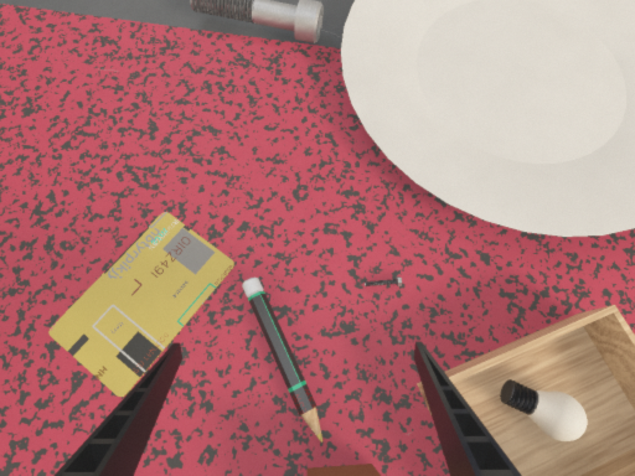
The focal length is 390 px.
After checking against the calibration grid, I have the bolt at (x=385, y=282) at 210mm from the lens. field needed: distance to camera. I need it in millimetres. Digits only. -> 210
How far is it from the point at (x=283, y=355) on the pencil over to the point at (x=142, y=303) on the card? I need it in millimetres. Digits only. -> 82
